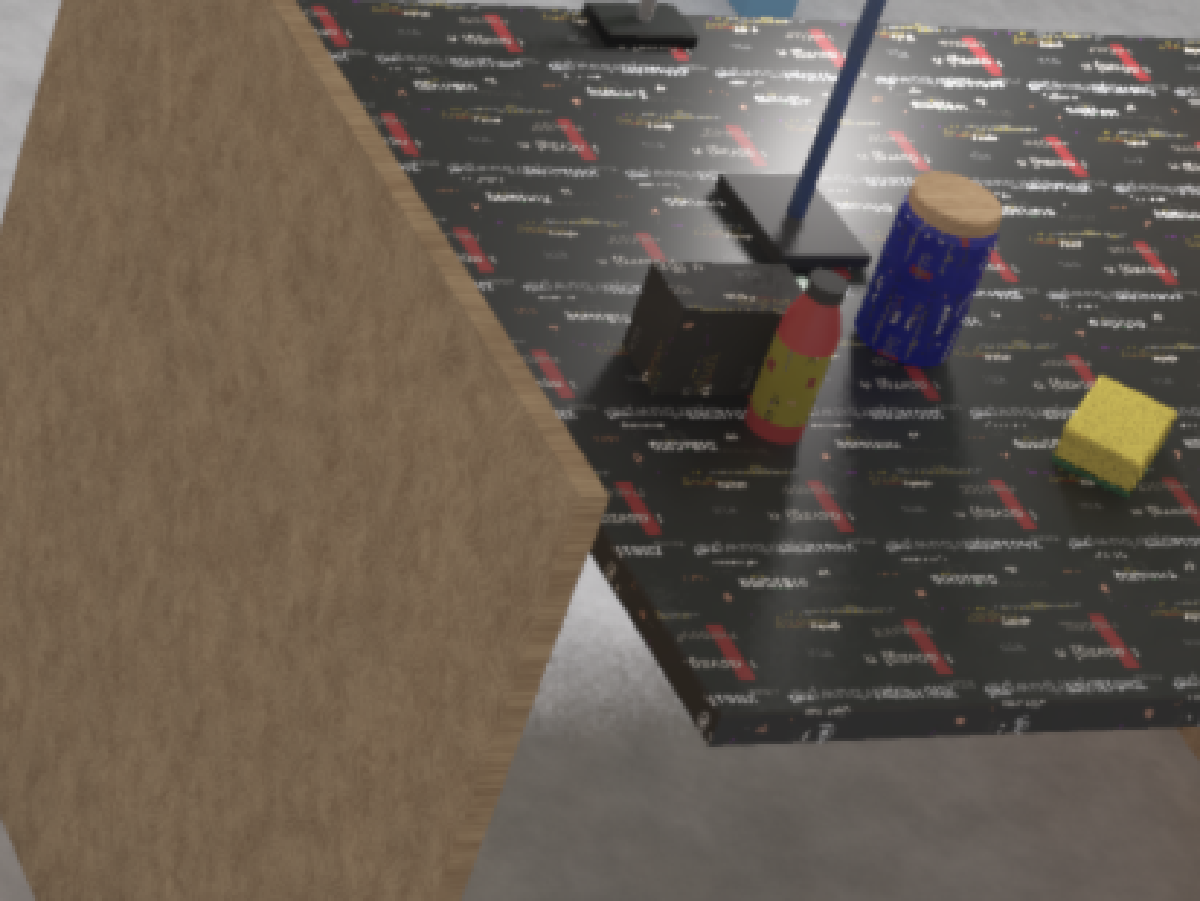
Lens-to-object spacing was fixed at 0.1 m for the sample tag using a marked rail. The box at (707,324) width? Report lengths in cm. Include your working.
Distance from the camera ≈ 328.2 cm
Edge pixels: (629, 328), (777, 328)
Apparent size = 777 − 629 = 148 px
Focal length ≈ 4360 px
Physical size = distance from the camera × apparent size ÷ focal length = 328.2 × 148 ÷ 4360 = 11.1 cm
